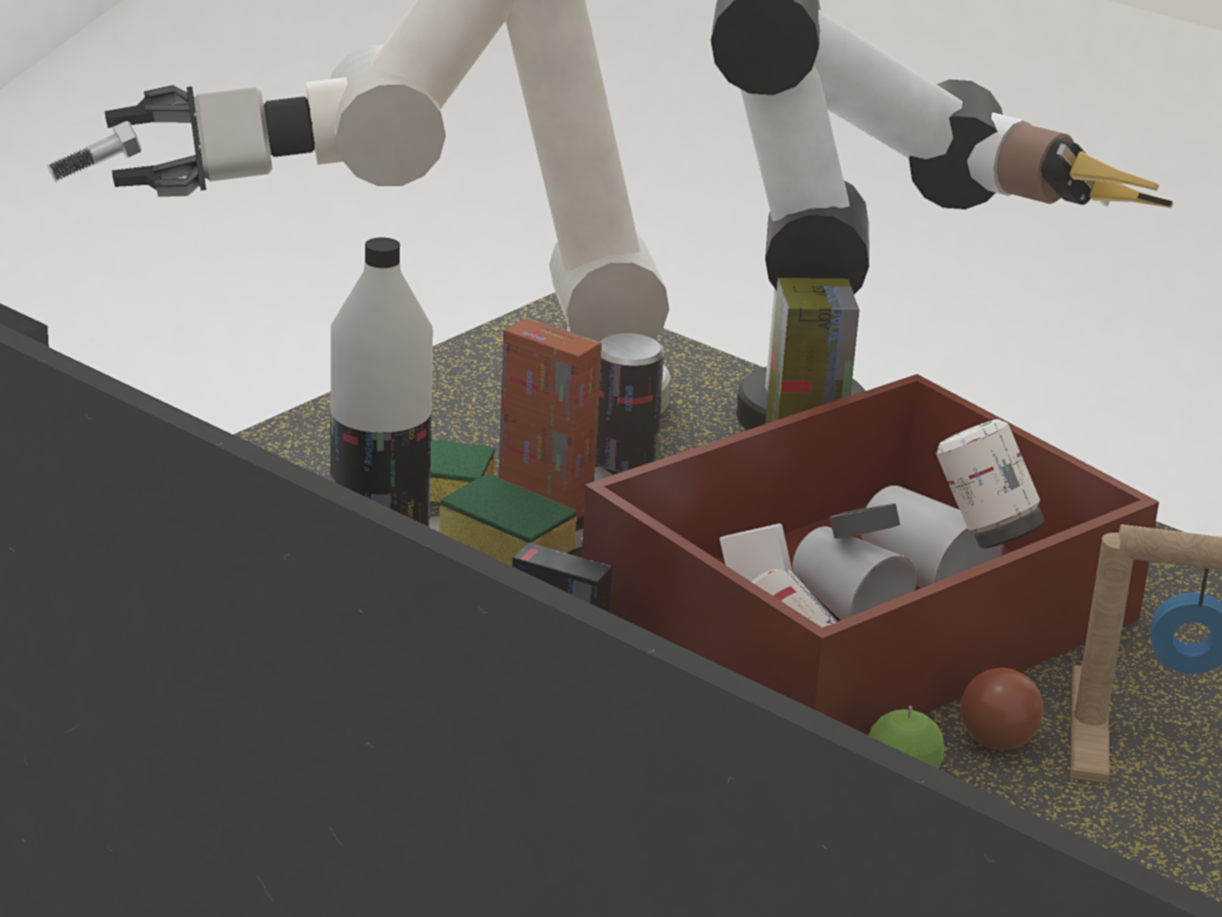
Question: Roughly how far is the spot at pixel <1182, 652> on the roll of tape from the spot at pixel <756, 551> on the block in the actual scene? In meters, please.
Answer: 0.38 m

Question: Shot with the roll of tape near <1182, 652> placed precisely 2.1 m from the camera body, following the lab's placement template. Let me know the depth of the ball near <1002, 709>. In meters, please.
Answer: 2.07 m

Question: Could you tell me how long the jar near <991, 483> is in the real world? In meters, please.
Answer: 0.1 m

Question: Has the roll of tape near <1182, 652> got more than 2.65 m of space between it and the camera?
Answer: nope

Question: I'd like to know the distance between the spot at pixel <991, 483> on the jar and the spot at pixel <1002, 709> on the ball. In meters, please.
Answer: 0.22 m

